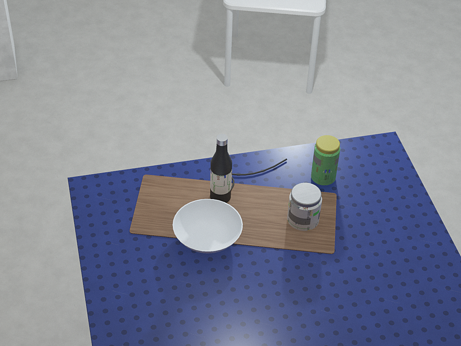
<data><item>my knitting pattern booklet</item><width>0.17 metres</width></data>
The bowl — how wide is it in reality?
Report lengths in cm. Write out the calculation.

Distance from the camera ≈ 246.3 cm
Edges: (173, 226), (242, 226)
Apparent size = 242 - 173 = 69 px
Focal length ≈ 910 px
Physical size = distance from the camera * apparent size / focal length = 246.3 * 69 / 910 = 18.7 cm
